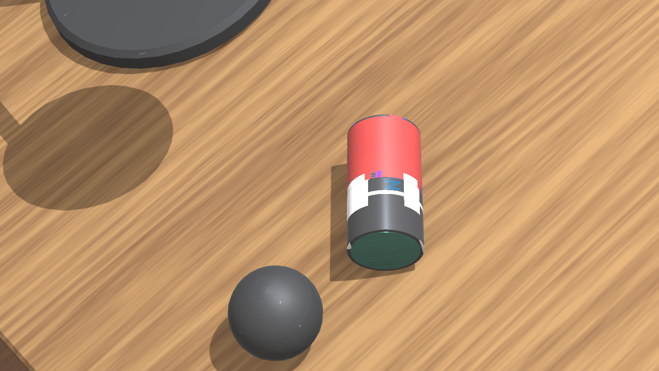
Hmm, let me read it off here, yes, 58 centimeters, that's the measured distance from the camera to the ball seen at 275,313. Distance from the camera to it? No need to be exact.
Seen from the camera, the ball seen at 275,313 lies at a depth of 58 centimeters.
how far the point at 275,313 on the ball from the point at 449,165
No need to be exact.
A straight line from the point at 275,313 on the ball to the point at 449,165 would be 12 centimeters long.
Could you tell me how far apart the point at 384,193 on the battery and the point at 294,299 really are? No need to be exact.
A string stretched from the point at 384,193 on the battery to the point at 294,299 would measure 6 centimeters.
